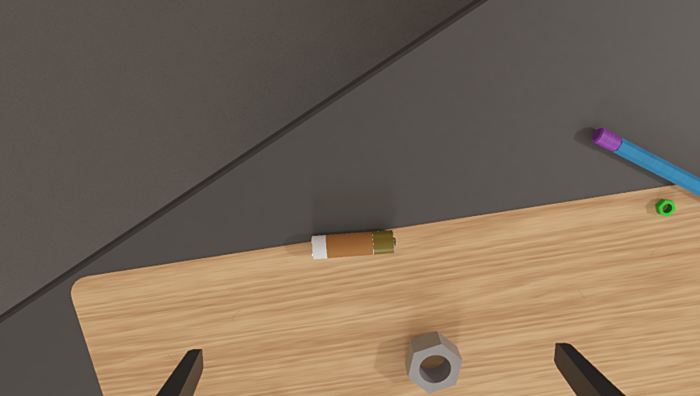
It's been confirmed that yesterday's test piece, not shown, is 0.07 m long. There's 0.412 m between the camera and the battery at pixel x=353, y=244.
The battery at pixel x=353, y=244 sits 0.412 m from the camera.
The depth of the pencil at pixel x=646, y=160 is 0.406 m.
